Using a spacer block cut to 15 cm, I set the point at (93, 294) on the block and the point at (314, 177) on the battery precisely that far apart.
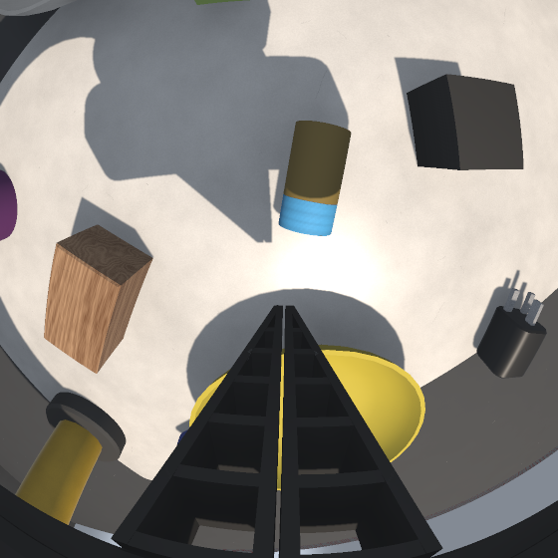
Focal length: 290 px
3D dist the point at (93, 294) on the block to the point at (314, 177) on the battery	15 cm
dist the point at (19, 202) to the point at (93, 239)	11.5 cm
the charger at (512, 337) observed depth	18.3 cm
